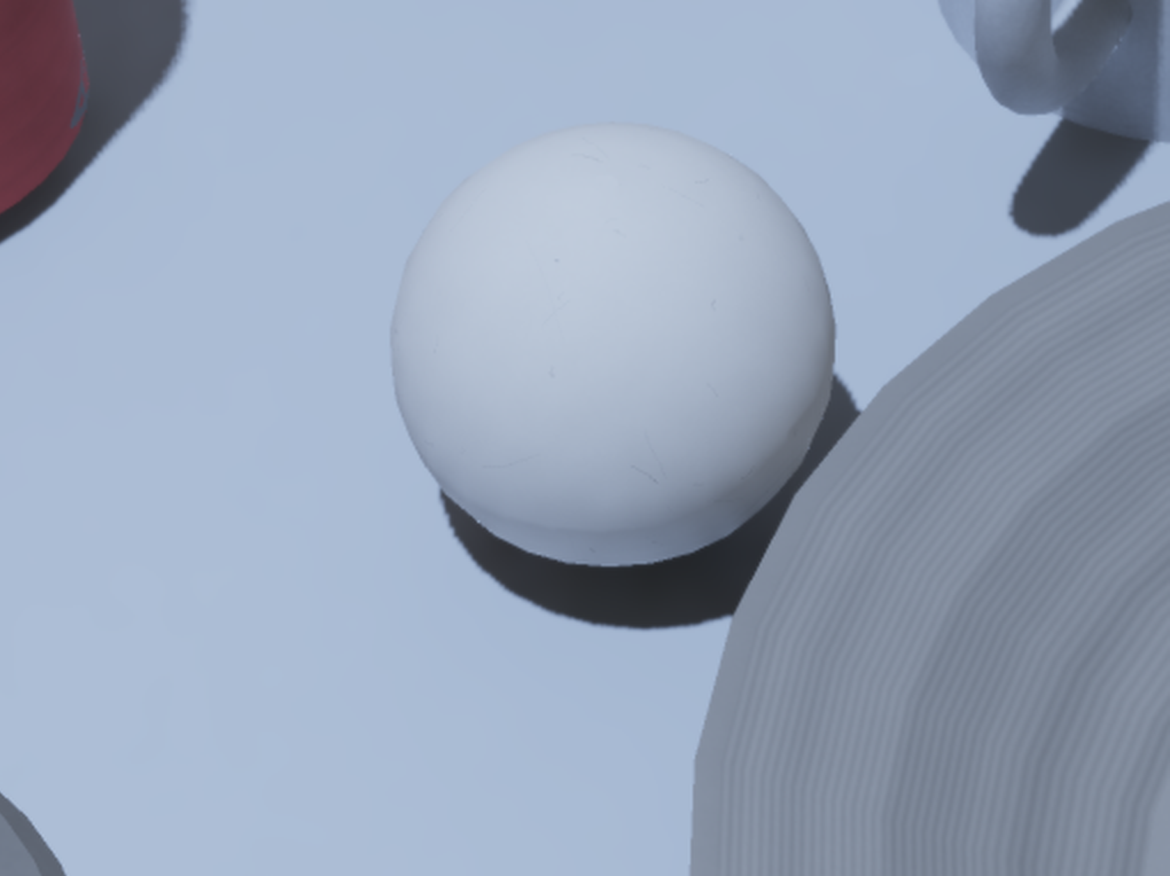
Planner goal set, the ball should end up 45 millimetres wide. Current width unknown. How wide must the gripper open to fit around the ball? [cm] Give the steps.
Depth ~ 38.2 cm
Edge pixels: (391, 343), (833, 343)
Apparent size = 833 - 391 = 442 px
Focal length ~ 3060 px
True size = depth * apparent size / focal length = 38.2 * 442 / 3060 = 5.5 cm
